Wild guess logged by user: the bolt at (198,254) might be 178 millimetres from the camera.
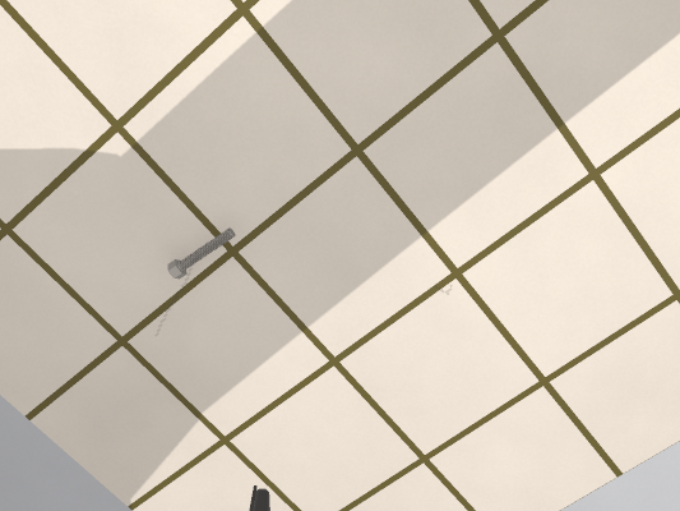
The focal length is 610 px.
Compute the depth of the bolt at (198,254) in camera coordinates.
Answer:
171 millimetres
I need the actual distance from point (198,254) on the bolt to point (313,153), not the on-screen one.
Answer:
43 millimetres
